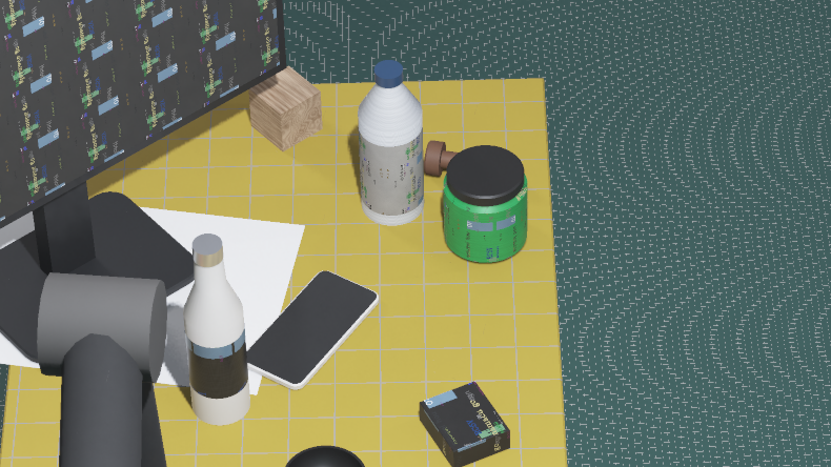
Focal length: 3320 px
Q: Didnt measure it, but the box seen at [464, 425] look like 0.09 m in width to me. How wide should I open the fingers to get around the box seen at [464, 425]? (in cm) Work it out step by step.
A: Distance from the camera ~ 332.6 cm
Opposite edges: (432, 437), (496, 412)
Apparent size = sqrt((496 - 432)**2 + (437 - 412)**2) = 69 px
Physical size = distance from the camera * apparent size / focal length = 332.6 * 69 / 3320 = 6.9 cm
